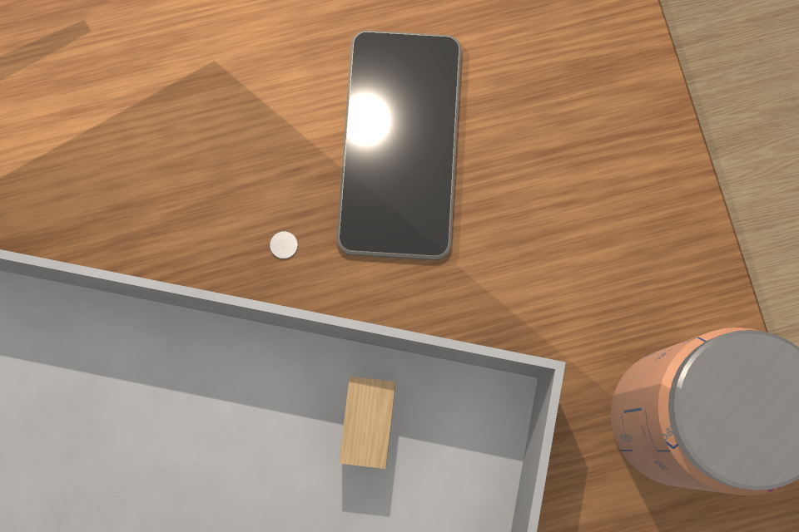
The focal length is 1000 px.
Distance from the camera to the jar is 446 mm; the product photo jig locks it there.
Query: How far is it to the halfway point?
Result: 223 mm.
